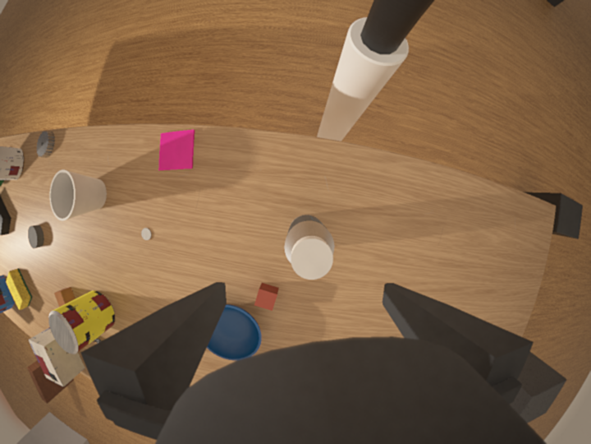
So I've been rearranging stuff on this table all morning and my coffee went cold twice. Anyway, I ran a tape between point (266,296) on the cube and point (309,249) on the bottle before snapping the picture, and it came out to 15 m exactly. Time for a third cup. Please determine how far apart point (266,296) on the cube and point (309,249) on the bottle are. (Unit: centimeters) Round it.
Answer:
15 m can't be right. It looks like about 15 cm.
